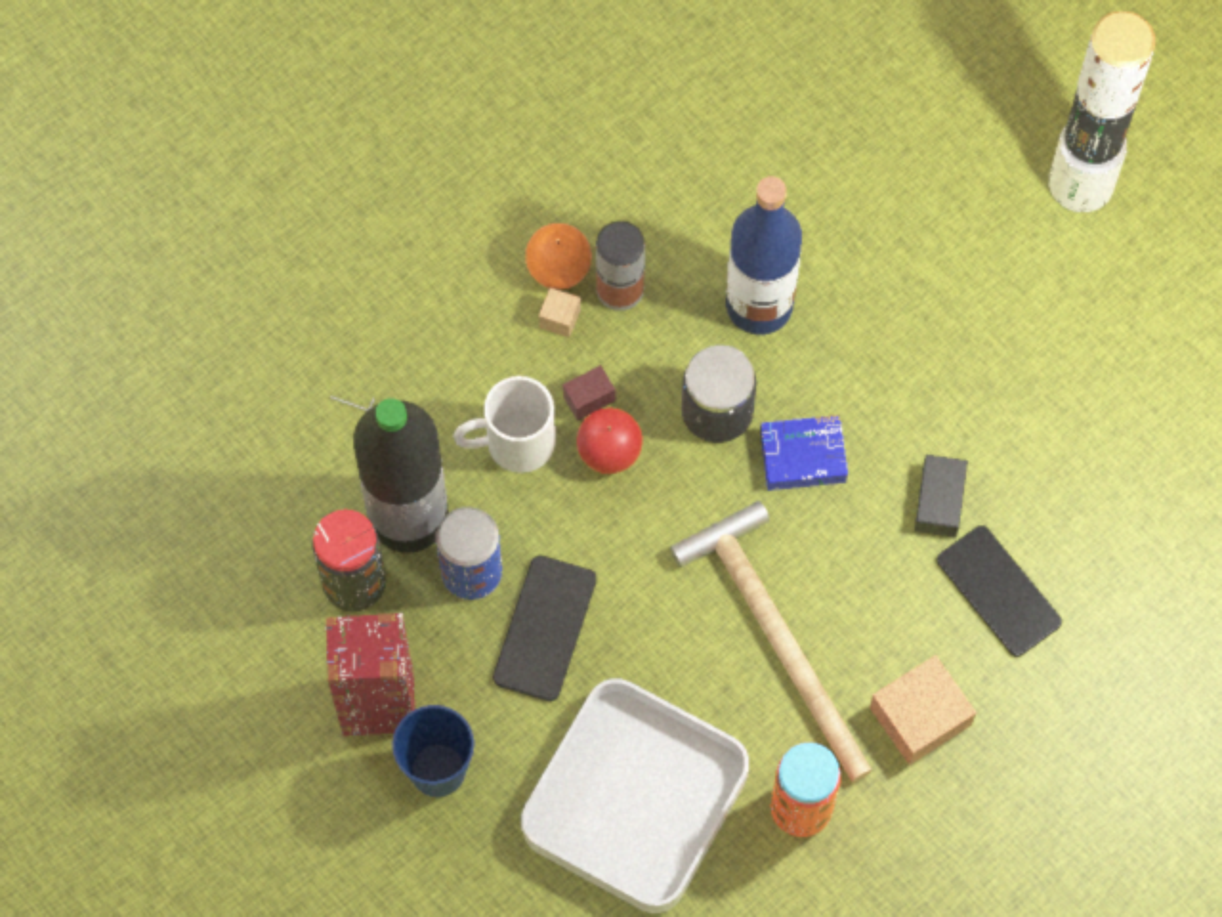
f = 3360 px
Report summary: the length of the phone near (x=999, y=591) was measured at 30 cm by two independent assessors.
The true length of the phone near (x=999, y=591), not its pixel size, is 30 cm.
